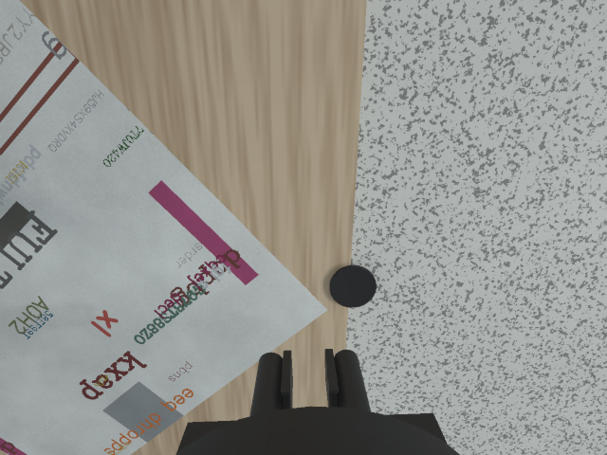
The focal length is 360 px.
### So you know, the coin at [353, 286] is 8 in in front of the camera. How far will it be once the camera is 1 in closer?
7 in.

